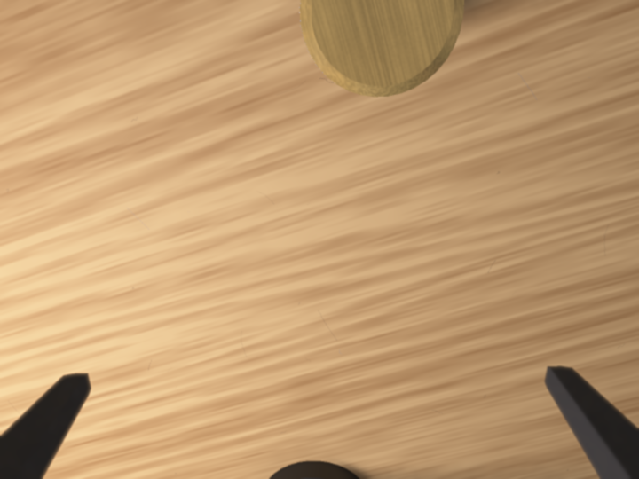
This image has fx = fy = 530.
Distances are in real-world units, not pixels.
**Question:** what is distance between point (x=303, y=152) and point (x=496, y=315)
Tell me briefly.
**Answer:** The distance from point (x=303, y=152) to point (x=496, y=315) is 17.2 centimeters.

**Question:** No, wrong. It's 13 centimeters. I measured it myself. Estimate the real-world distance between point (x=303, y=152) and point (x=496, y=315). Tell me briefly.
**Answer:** From point (x=303, y=152) to point (x=496, y=315) it is 13 centimeters.

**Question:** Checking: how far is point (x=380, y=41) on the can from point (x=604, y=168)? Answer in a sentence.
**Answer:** The direct distance between point (x=380, y=41) on the can and point (x=604, y=168) works out to 16.2 centimeters.

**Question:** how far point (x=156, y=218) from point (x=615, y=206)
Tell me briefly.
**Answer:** The straight-line distance between point (x=156, y=218) and point (x=615, y=206) is 21.9 centimeters.

